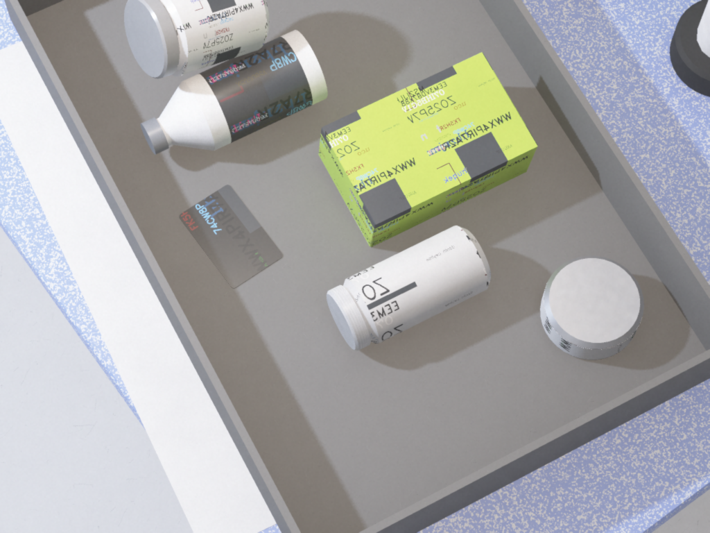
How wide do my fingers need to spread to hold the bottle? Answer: 0.07 metres.
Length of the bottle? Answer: 0.16 metres.
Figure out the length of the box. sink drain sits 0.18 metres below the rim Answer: 0.17 metres.
